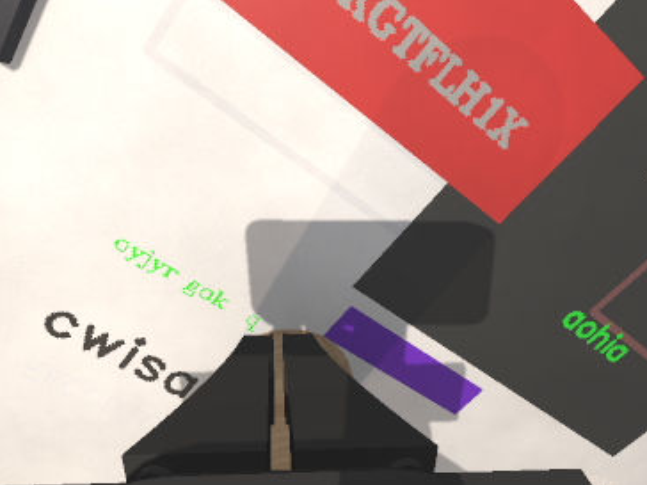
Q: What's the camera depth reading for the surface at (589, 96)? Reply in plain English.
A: The camera is separated from the surface at (589, 96) by 15.5 cm.
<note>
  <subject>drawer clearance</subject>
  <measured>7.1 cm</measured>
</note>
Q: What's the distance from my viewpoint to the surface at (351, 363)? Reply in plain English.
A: The distance between the lens and the surface at (351, 363) is 18.8 cm.
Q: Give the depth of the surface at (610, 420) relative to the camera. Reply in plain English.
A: The distance between the lens and the surface at (610, 420) is 22.3 cm.
